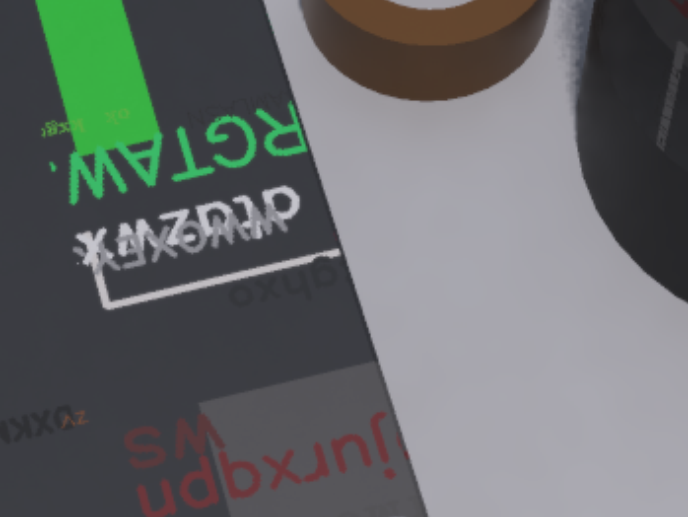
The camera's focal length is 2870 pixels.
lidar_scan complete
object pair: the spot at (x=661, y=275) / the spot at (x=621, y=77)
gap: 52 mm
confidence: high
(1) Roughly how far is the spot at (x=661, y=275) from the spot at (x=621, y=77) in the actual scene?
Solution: That's given as 52 mm.
